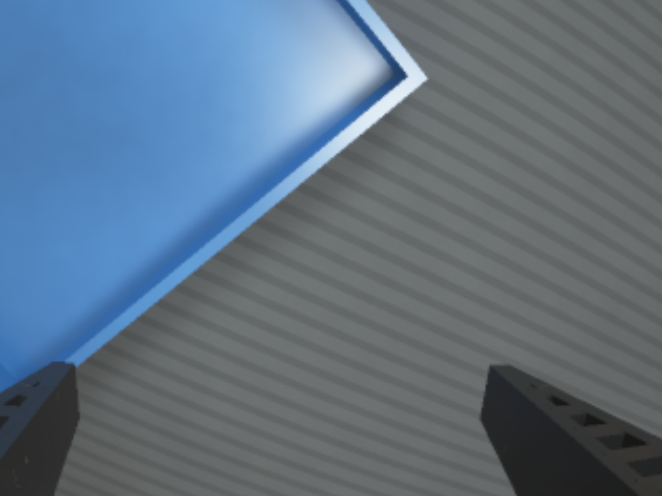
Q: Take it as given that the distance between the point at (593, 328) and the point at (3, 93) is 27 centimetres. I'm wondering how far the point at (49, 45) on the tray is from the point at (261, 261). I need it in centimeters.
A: 11.7 centimeters
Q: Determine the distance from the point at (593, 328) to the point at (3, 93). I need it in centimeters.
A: It's 27 centimeters, as stated.
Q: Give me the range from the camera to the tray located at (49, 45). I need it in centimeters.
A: It's 21 centimeters away.
